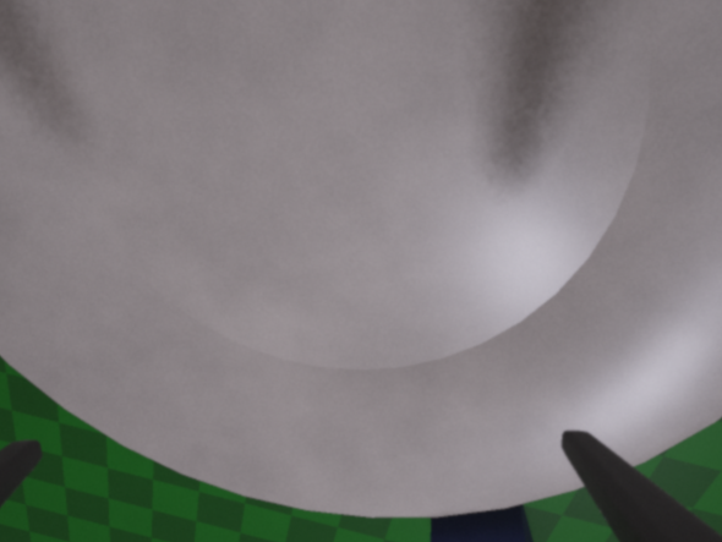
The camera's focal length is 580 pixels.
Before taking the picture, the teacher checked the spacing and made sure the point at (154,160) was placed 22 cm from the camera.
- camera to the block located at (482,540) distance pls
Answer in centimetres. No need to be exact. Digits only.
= 27
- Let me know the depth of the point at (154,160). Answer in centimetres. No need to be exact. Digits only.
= 22
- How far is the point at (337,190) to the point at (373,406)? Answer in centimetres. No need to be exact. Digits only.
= 10
